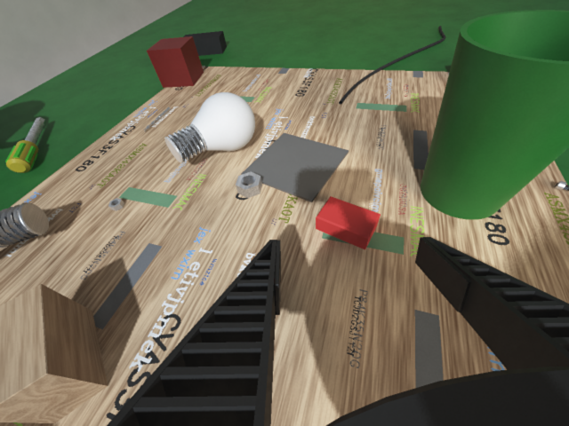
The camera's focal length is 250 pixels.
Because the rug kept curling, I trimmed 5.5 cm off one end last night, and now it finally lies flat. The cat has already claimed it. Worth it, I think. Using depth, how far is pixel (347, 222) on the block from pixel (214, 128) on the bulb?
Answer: 13.9 cm
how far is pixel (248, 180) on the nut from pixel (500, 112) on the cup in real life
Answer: 16.7 cm
